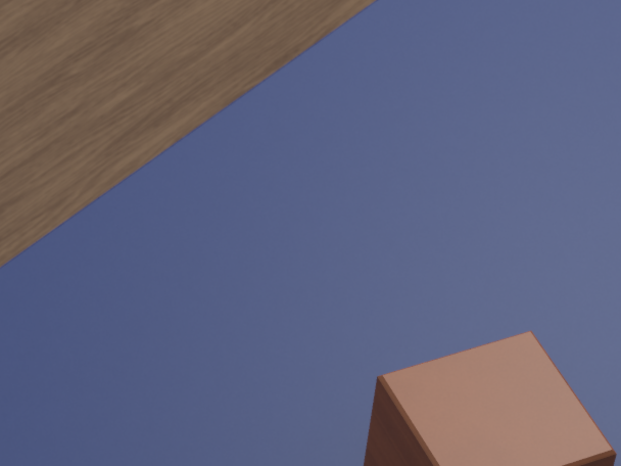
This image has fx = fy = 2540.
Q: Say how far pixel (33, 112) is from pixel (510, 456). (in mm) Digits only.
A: 1495
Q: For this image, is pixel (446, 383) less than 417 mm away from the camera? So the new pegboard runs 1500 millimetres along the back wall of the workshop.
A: nope
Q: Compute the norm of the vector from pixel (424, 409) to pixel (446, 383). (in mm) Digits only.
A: 12
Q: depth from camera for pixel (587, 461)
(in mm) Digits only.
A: 680
